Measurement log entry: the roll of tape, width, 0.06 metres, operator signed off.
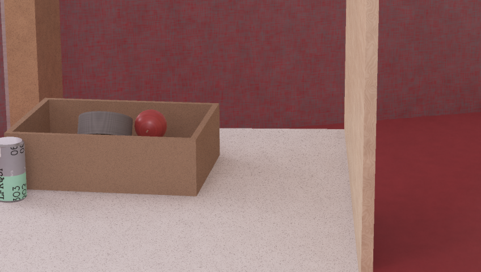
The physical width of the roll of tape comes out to 0.06 metres.
